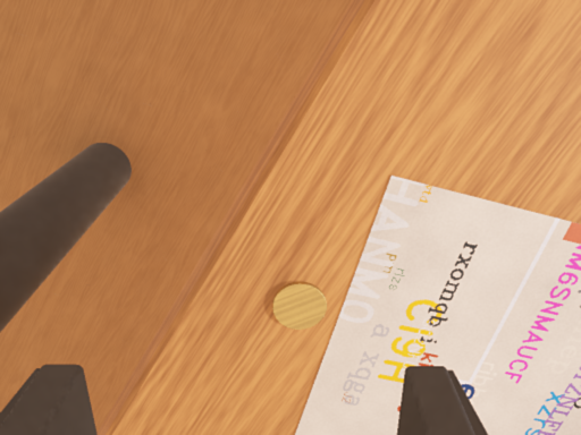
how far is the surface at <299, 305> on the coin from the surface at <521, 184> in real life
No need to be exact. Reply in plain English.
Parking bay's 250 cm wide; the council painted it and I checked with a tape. My estimate is 8 cm.
